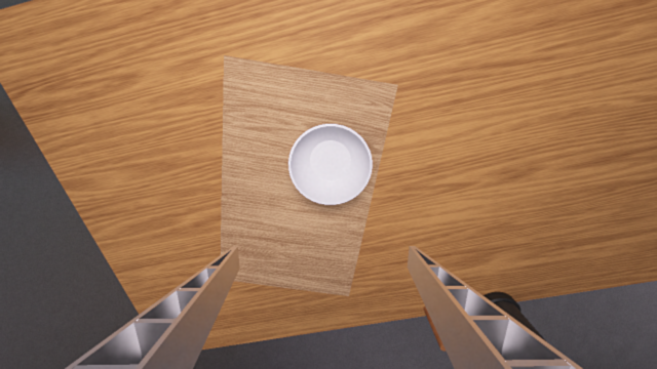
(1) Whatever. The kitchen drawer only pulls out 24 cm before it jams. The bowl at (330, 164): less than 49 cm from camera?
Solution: yes
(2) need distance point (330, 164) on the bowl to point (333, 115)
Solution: Roughly 8 cm in a straight line.
